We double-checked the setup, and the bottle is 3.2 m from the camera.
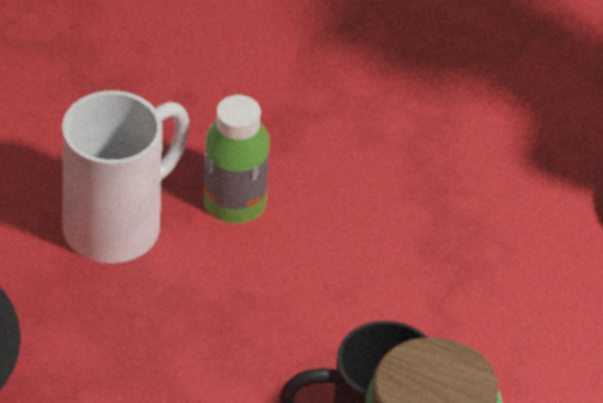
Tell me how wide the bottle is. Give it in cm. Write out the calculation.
Depth = 320.0 cm (given)
Edges: (205, 158), (267, 160)
Size in pixels = sqrt((267 - 205)^2 + (160 - 158)^2) = 62 px
Focal length: about 4260 px
Actual size = depth * size in pixels / focal length = 320.0 * 62 / 4260 = 4.7 cm
